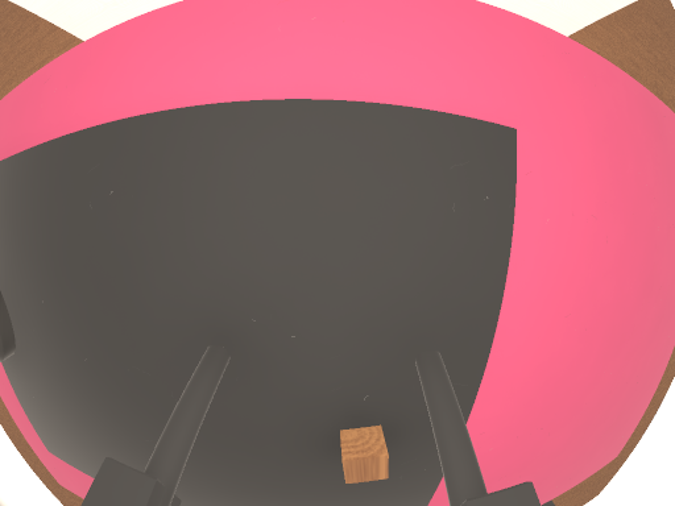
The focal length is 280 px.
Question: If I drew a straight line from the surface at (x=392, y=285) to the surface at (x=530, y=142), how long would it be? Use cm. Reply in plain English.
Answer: 10.7cm

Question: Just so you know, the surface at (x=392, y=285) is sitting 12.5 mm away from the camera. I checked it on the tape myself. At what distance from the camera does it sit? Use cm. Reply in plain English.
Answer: I think there's been a mix-up: it looks like 12.5cm, not 12.5 mm.

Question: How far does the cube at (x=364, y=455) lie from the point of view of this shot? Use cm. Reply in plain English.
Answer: I'd estimate 12.1cm.

